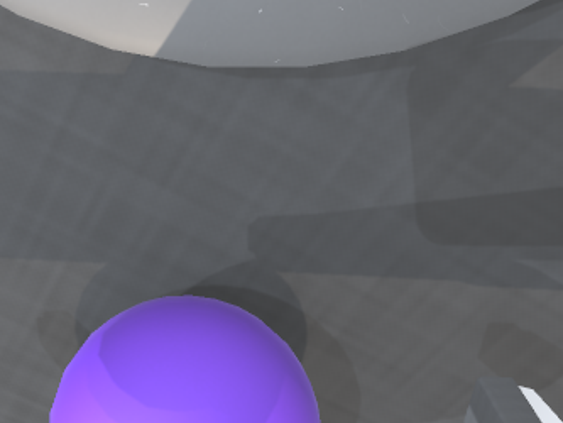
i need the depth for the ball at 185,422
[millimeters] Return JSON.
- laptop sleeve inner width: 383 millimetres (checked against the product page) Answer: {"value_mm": 104}
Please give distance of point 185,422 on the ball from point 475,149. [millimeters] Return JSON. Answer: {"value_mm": 79}
